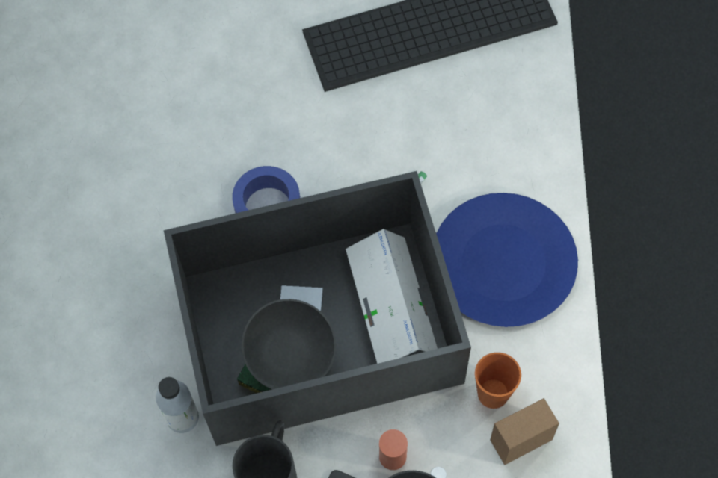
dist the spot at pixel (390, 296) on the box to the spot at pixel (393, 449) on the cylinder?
My estimate is 0.24 m.
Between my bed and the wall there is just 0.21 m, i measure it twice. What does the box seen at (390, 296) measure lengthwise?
I'd put the box seen at (390, 296) at 0.21 m.
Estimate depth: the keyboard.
Looks like 2.36 m.
